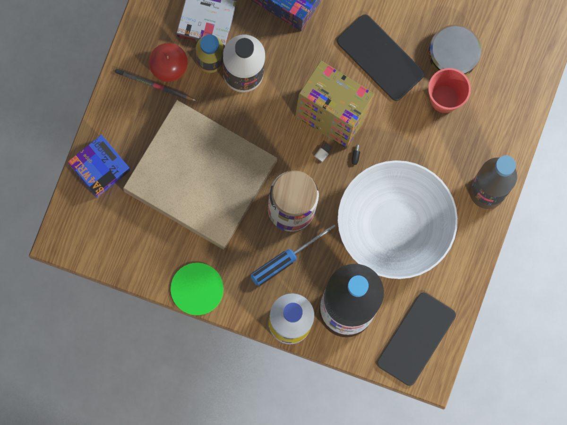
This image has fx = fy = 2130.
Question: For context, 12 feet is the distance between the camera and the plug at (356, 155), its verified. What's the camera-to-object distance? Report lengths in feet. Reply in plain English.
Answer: It's 12 feet away.

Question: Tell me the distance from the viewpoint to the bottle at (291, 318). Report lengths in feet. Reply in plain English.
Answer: That's 11.4 feet.

